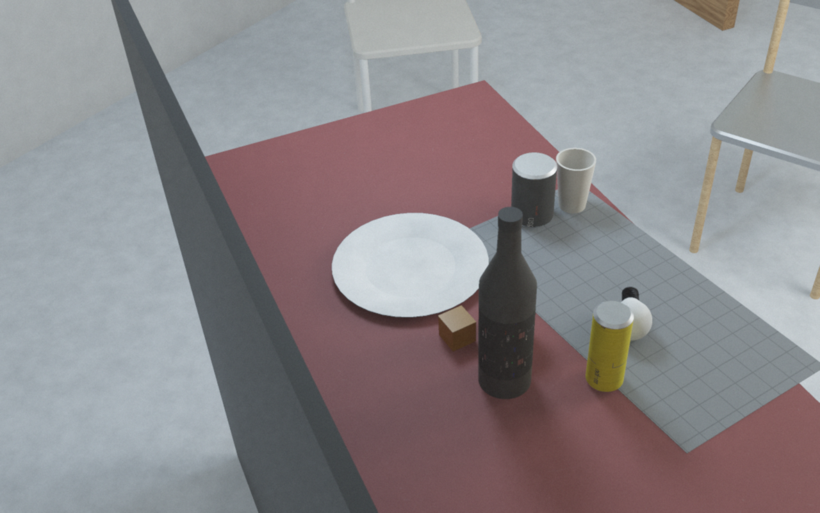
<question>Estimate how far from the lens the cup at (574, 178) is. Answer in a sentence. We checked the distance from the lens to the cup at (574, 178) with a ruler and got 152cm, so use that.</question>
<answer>It's 152cm away.</answer>
